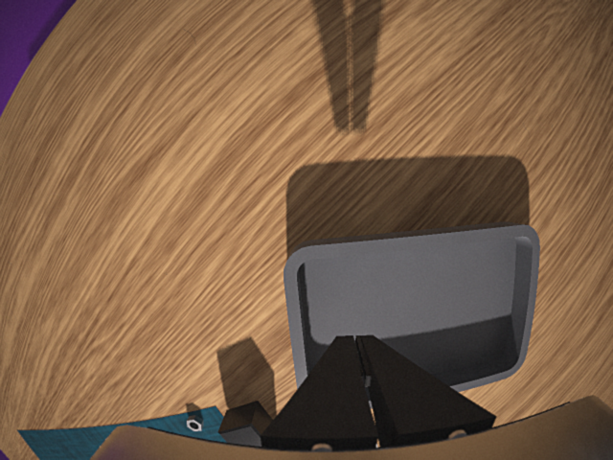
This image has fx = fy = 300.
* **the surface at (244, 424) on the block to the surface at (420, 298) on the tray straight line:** 148 millimeters
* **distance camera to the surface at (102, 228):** 189 millimeters
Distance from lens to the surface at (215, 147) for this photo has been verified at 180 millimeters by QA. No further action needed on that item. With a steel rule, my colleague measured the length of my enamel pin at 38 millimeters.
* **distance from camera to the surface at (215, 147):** 180 millimeters
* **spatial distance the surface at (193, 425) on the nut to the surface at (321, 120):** 257 millimeters
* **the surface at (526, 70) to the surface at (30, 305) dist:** 490 millimeters
